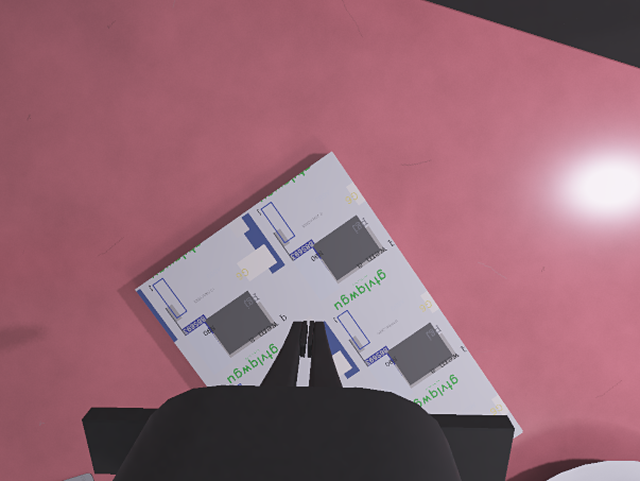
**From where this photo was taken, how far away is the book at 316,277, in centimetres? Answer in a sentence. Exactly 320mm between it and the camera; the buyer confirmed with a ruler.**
The answer is 32 cm.

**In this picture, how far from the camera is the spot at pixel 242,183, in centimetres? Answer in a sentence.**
The depth is 32.6 cm.

